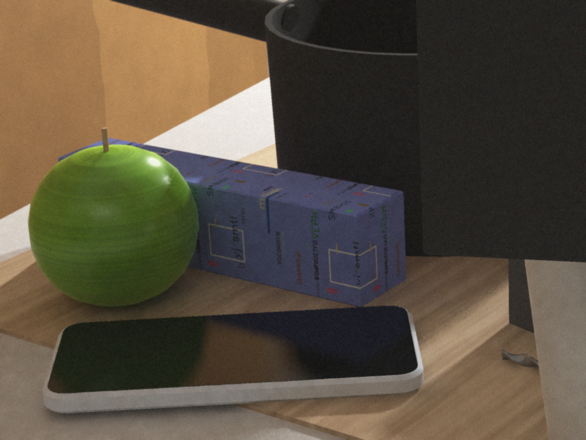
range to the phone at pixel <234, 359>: 627 millimeters.
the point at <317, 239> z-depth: 690 millimeters.
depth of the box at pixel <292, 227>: 697 millimeters.
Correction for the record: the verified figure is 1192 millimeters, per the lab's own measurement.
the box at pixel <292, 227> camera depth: 1192 millimeters.
